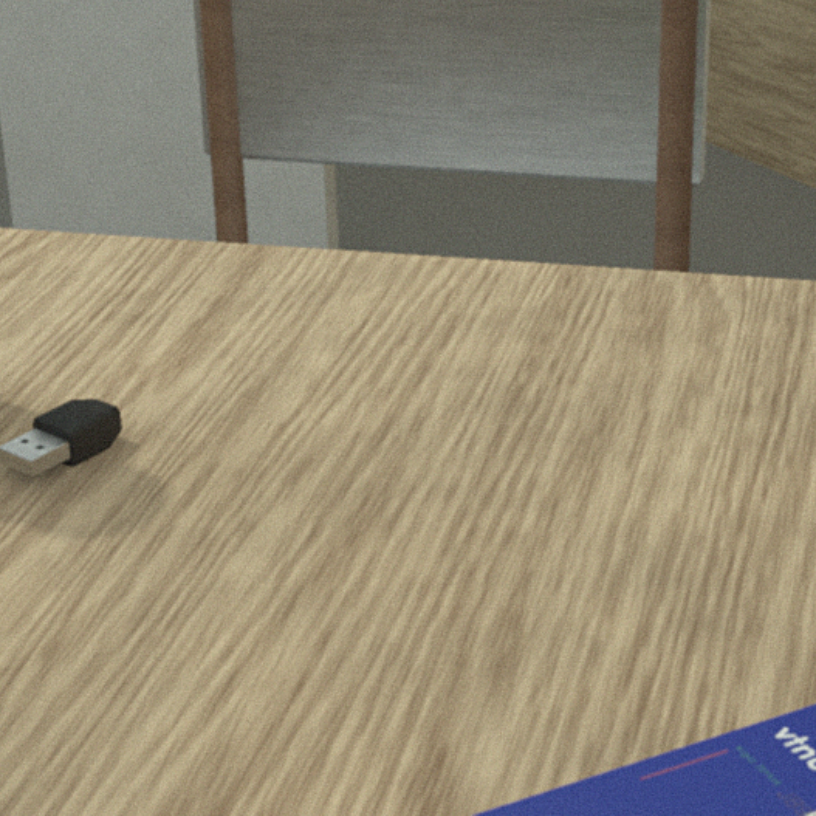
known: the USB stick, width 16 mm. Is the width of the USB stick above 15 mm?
yes

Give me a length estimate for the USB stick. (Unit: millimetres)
It's 34 mm long.

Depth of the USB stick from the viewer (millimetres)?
505 mm.

